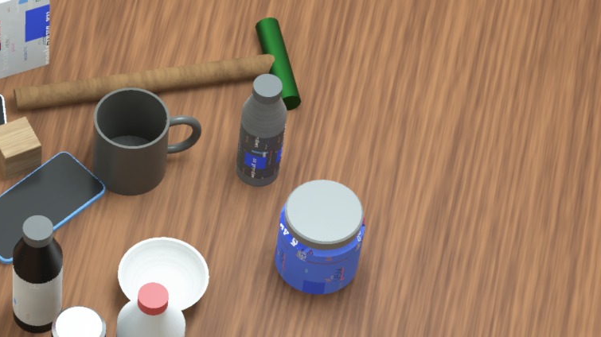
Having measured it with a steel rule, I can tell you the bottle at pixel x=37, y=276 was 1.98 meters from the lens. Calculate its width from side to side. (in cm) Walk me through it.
Depth = 198.0 cm (given)
Edges: (13, 274), (61, 274)
Size in the image = 61 - 13 = 48 px
Focal length: about 2740 px
Actual size = depth * size in the image / focal length = 198.0 * 48 / 2740 = 3.5 cm
